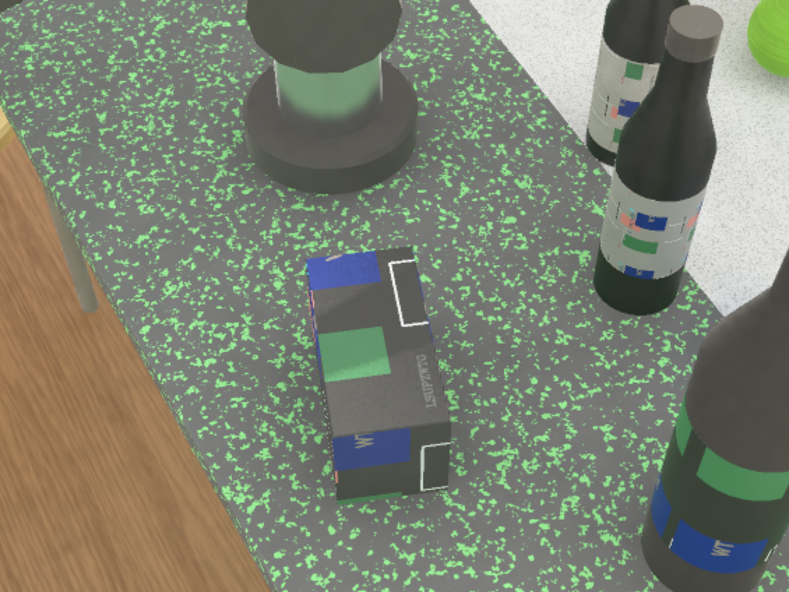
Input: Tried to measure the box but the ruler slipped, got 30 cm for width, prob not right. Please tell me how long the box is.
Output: 16 cm.
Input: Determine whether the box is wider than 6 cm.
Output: Yes.
